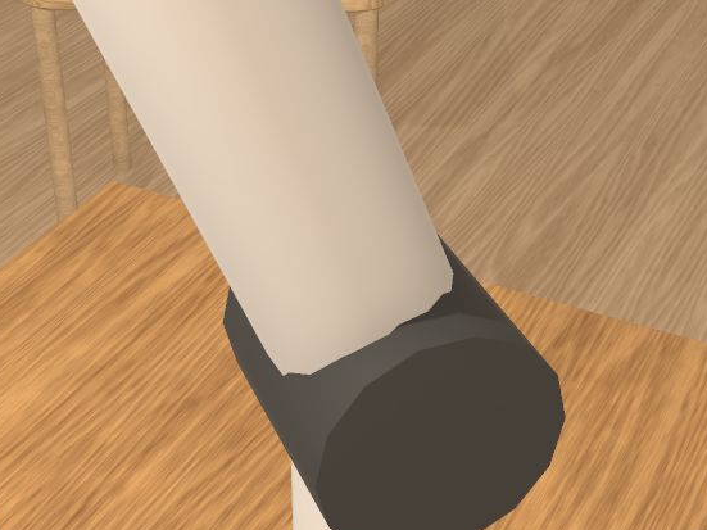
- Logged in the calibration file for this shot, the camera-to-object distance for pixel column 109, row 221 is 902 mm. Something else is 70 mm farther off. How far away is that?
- 972 mm.
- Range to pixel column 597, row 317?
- About 817 mm.
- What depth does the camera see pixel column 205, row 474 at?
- About 705 mm.
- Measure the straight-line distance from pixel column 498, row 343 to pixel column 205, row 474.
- About 326 mm.
